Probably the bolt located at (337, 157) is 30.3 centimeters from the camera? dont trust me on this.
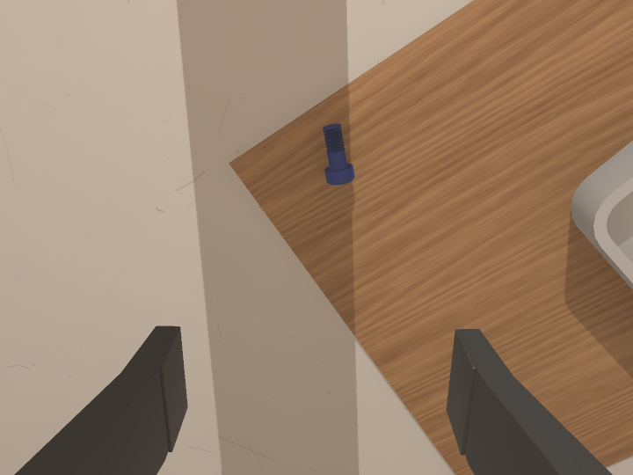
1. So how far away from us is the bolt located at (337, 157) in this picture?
Roughly 28.6 centimeters
